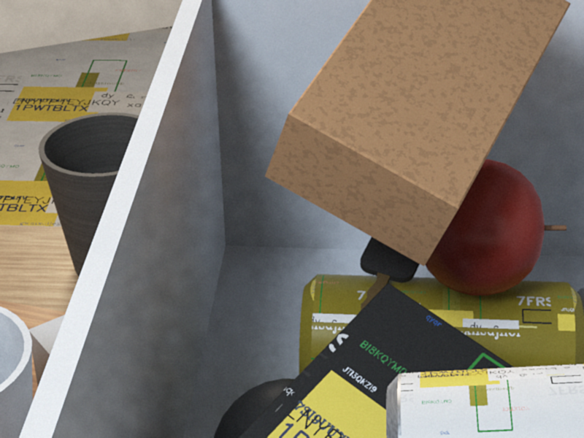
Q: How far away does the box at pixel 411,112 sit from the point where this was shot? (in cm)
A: 51.4
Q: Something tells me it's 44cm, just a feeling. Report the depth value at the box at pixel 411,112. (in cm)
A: 51.4
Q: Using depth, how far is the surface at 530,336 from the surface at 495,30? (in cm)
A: 13.8
